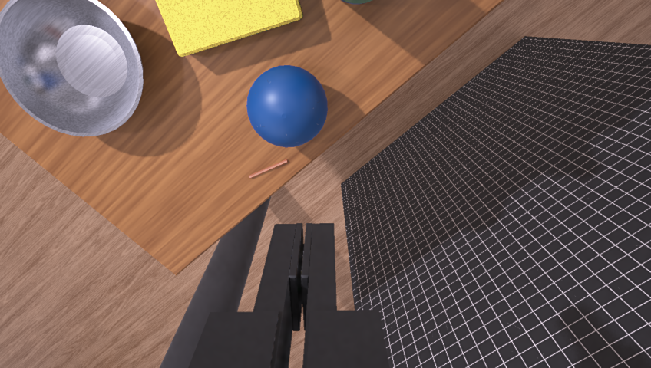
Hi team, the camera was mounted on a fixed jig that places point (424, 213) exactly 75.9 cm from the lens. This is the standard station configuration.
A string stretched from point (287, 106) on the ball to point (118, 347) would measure 157.2 cm.
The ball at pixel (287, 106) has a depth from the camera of 25.9 cm.
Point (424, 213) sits 75.9 cm from the camera.
